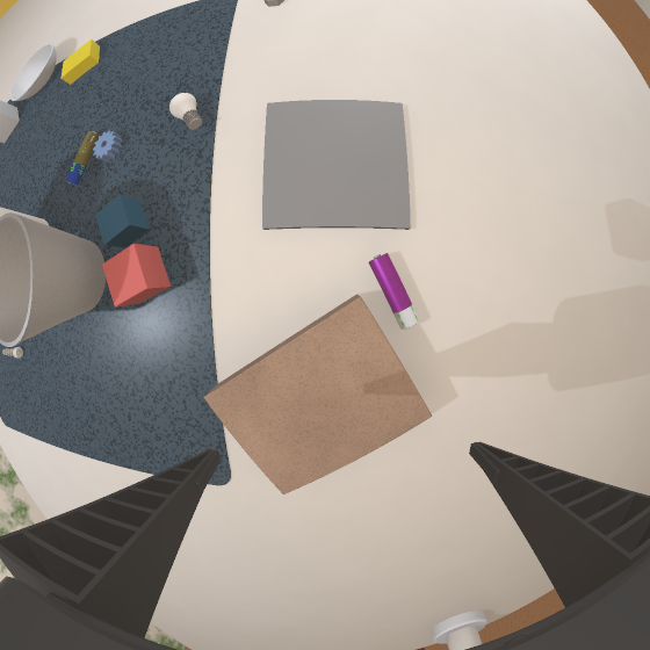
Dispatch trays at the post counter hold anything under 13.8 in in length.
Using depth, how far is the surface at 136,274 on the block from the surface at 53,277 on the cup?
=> ~2.4 in
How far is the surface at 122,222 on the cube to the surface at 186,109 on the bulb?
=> Somewhere around 3.8 in.
